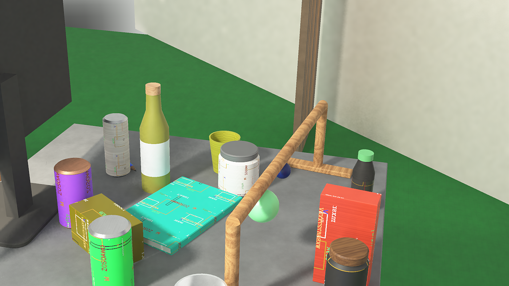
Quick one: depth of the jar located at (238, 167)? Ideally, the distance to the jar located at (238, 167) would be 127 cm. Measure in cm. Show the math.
Physical size ≈ 8.4 cm
Endpoints: (218, 168), (259, 169)
Apparent size = √((259 − 218)² + (169 − 168)²) = 41 px
Focal length ≈ 630 px
Distance from the camera = focal length × physical size ÷ apparent size = 630 × 8.4 ÷ 41 = 129.1 cm
